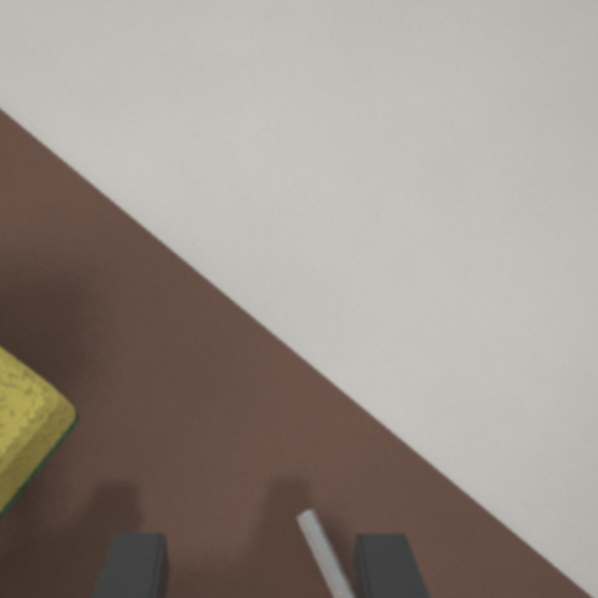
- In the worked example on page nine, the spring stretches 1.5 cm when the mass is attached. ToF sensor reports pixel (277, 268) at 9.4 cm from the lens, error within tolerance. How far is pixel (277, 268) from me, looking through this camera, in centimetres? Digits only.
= 9.4
